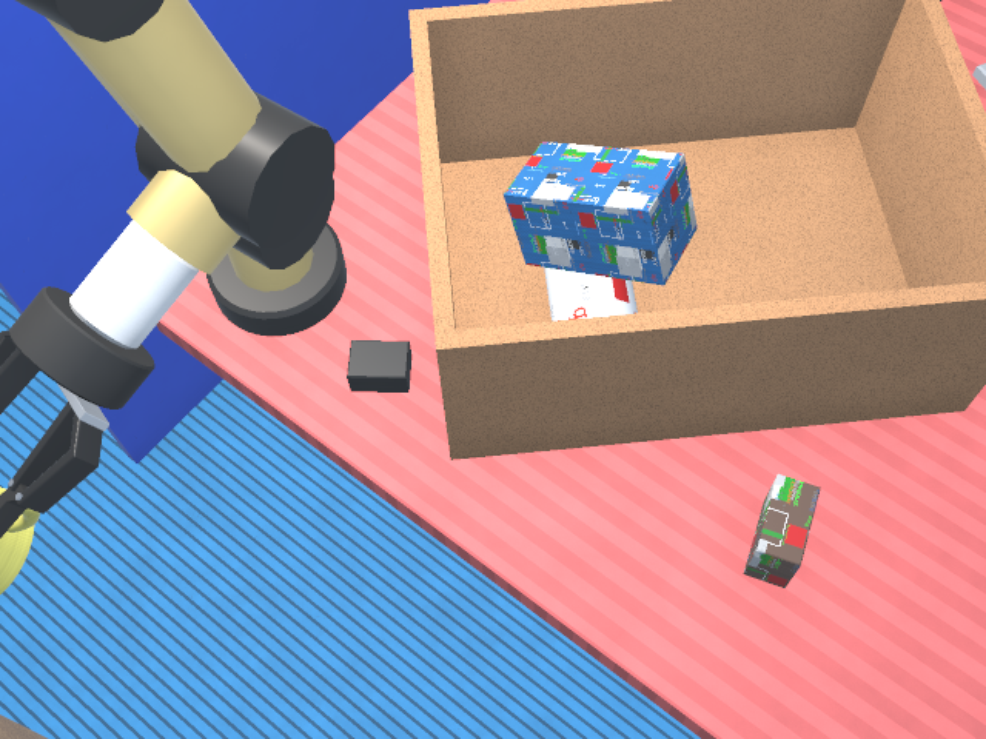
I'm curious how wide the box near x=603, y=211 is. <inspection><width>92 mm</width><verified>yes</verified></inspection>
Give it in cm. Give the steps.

Real size = 9.2 cm (your figure)
There's nothing to calculate: the width is 9.2 cm.
